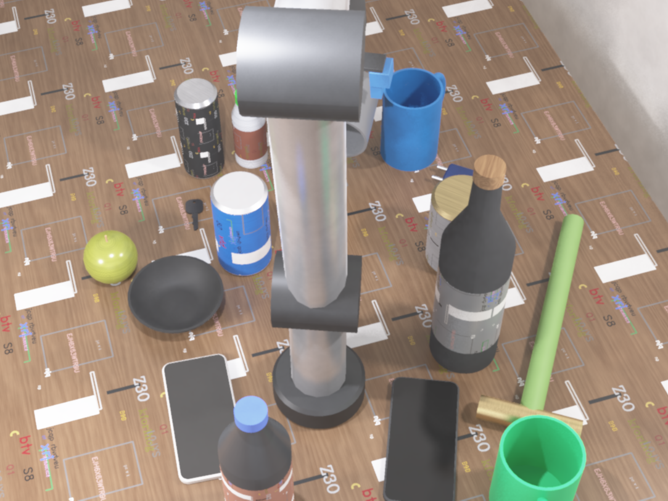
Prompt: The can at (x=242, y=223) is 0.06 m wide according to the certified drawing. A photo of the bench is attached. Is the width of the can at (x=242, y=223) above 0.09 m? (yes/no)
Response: no

